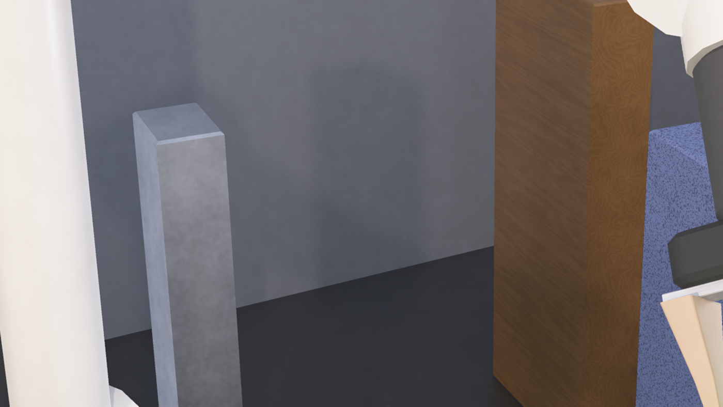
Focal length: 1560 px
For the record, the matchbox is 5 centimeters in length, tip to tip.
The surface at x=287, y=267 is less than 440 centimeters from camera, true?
yes
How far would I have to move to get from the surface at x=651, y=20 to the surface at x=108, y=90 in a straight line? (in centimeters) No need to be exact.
272 centimeters
